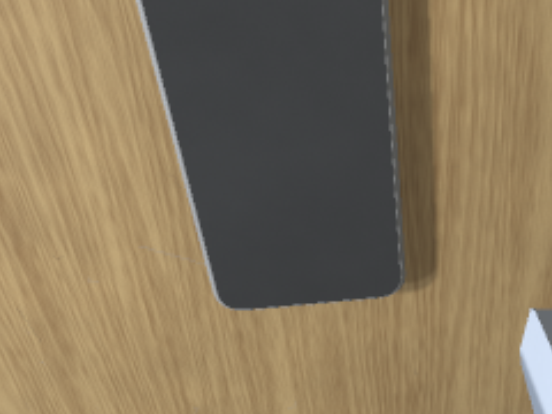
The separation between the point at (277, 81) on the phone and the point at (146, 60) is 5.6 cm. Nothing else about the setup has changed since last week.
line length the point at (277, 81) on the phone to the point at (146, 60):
5.6 cm.
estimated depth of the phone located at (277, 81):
26.5 cm.
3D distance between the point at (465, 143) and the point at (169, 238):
14.7 cm.
